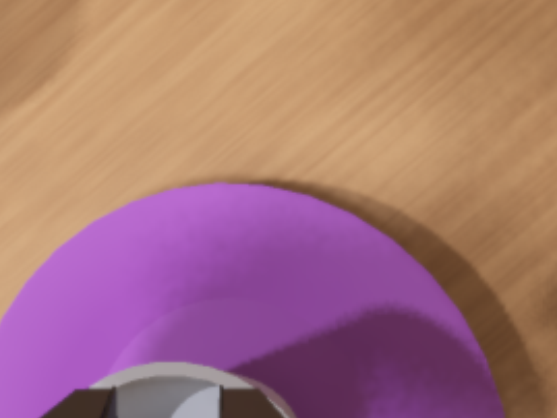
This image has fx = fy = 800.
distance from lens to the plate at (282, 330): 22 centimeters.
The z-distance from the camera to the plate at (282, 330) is 22 centimeters.
